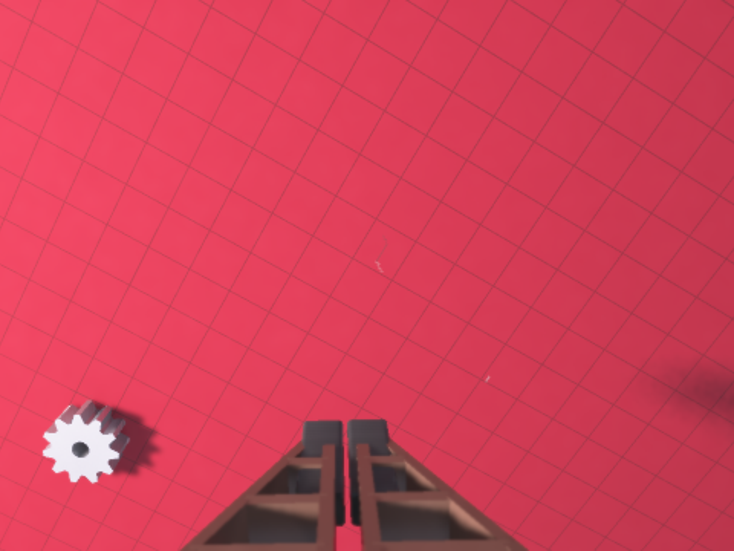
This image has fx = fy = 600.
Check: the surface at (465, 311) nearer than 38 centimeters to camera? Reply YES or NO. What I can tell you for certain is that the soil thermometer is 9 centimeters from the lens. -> YES
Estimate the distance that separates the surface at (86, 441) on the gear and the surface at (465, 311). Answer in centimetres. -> 17
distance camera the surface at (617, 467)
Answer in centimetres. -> 27
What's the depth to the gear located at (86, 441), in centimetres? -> 24
